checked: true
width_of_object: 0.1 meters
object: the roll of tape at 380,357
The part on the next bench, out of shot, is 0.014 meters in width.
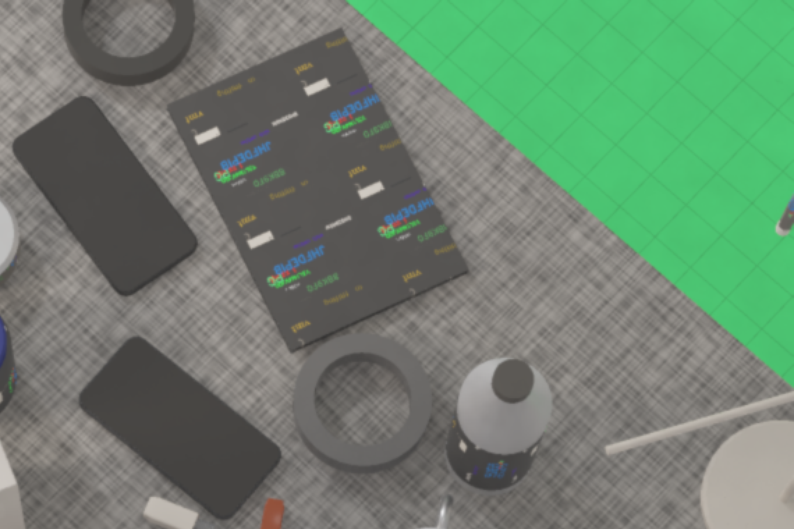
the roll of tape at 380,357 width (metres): 0.1
